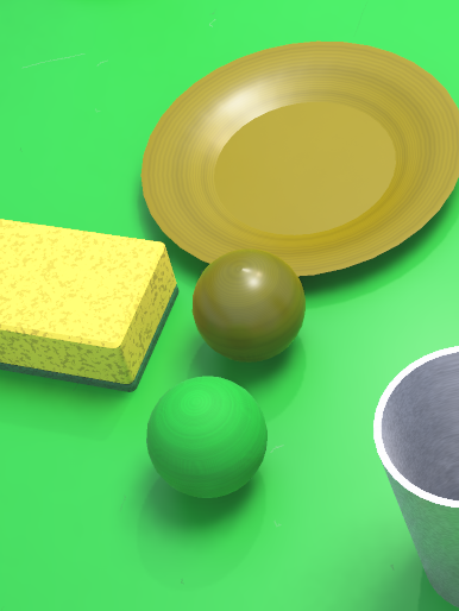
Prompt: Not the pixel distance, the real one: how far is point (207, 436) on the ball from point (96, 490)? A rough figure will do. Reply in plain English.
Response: approx 8 cm

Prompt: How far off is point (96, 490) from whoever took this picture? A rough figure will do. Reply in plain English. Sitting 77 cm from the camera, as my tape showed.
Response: It's 77 cm away.

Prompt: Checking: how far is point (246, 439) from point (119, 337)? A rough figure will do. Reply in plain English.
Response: It comes to 9 cm.

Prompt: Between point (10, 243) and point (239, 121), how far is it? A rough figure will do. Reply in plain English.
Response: Straight line: 16 cm.

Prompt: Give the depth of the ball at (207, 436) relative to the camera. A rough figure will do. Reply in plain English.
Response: 71 cm from the camera.

